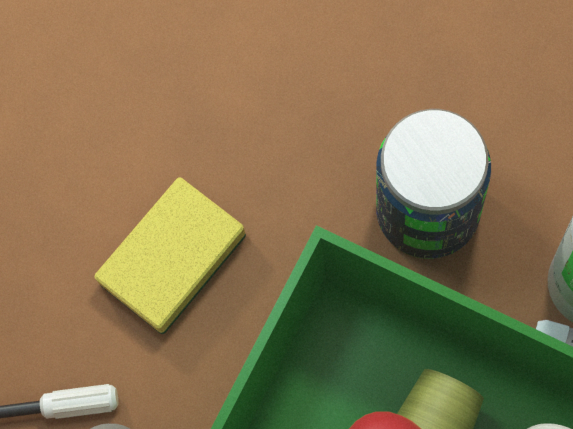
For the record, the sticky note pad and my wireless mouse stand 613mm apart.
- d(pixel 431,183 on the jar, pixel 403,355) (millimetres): 168
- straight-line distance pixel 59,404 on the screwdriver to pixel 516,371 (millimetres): 356
